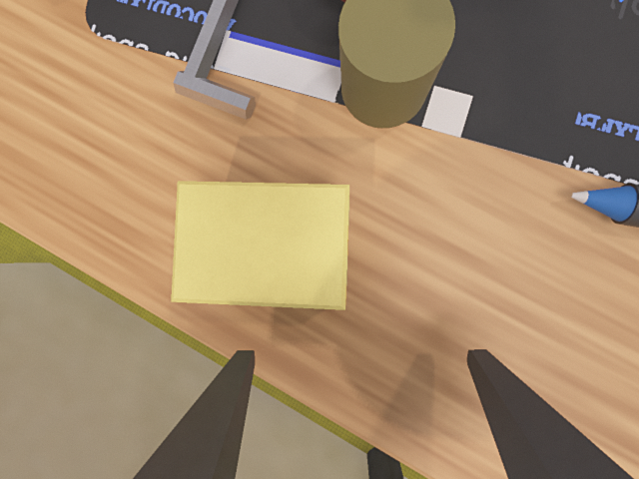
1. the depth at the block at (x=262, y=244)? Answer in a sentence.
The distance from the camera to the block at (x=262, y=244) is 110 mm.
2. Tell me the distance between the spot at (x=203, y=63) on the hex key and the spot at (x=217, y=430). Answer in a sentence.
The straight-line distance between the spot at (x=203, y=63) on the hex key and the spot at (x=217, y=430) is 125 mm.
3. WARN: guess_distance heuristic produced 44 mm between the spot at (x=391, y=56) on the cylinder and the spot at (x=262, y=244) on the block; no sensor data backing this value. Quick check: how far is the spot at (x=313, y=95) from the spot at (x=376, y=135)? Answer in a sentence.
Going straight from the spot at (x=313, y=95) to the spot at (x=376, y=135) covers 29 mm.
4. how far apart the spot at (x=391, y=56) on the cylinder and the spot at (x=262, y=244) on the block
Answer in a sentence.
In the real scene, the spot at (x=391, y=56) on the cylinder and the spot at (x=262, y=244) on the block are separated by 64 mm, point to point.
